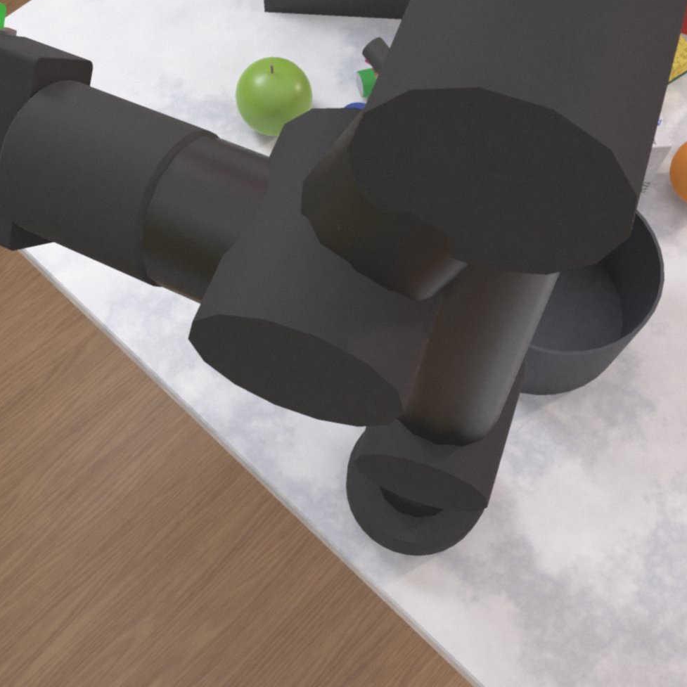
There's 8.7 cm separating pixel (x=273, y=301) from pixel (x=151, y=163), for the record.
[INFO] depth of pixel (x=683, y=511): 73.4 cm
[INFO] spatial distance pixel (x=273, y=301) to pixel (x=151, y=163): 8.7 cm
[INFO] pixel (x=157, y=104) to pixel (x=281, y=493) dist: 42 cm
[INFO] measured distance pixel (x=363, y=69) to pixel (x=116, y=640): 100 cm
